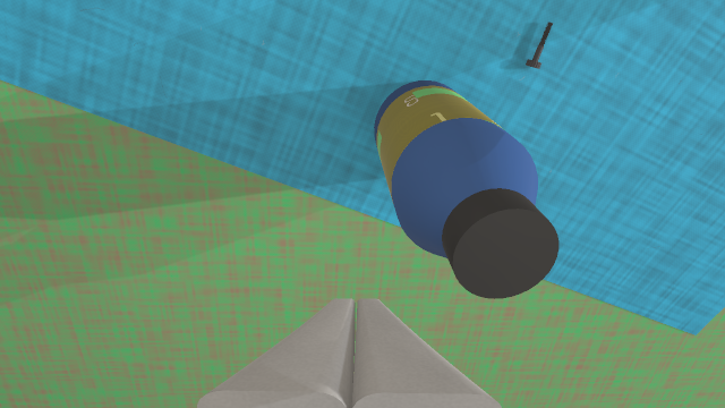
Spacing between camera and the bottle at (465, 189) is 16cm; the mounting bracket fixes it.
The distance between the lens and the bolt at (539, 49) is 26.4cm.
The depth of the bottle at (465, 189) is 16cm.
